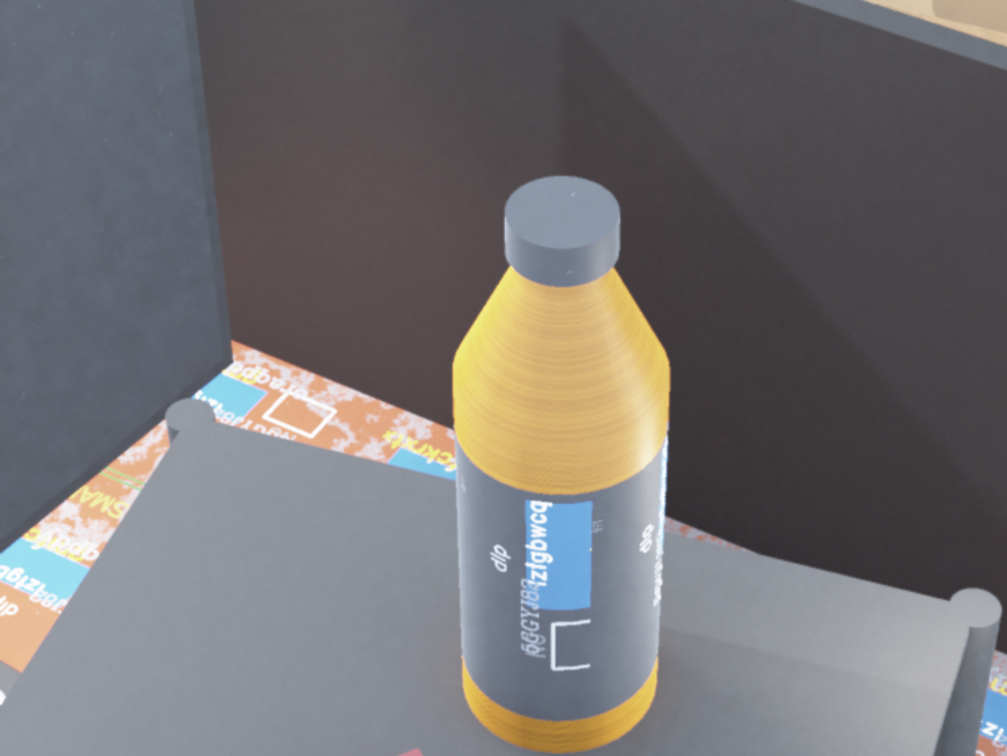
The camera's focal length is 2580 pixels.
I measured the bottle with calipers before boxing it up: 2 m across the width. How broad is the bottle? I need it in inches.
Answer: About 2 inches, going by the photo. Is 2 m a typo?
